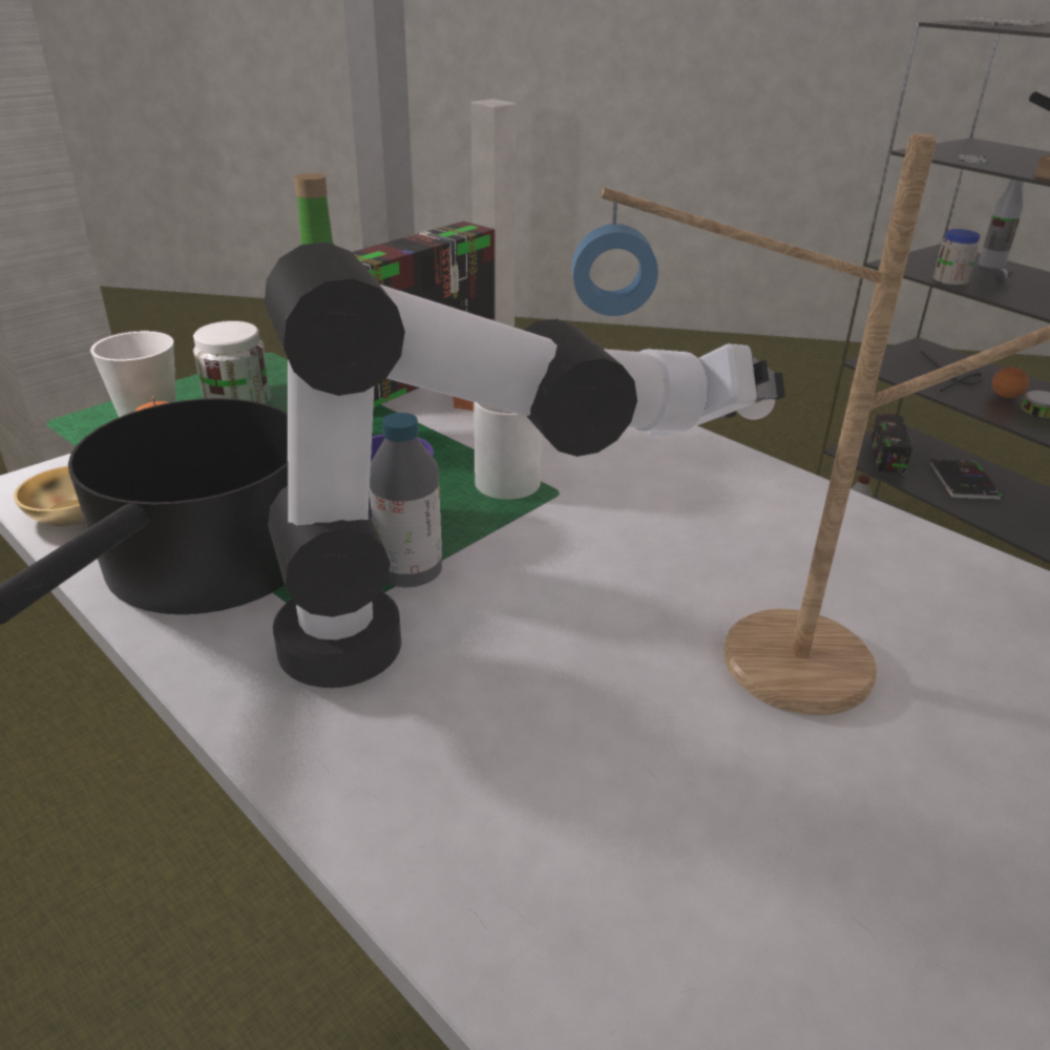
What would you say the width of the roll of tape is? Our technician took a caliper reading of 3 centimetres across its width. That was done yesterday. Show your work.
Physical size = 3.0 cm (as stated)
No estimate is needed, so the answer is 3.0 cm.
